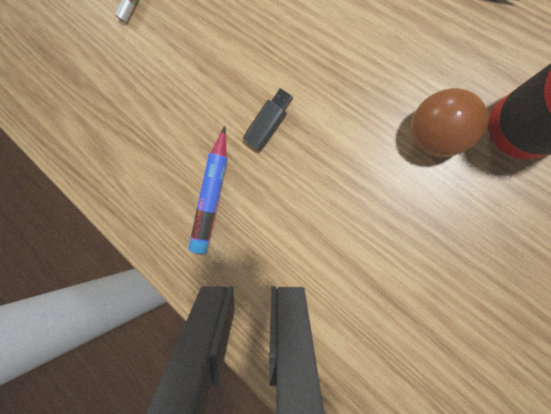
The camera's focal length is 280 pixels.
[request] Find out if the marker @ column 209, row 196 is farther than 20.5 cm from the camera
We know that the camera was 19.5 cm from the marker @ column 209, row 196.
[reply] no
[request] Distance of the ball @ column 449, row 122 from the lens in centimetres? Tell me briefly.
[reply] 13.8 cm from the camera.
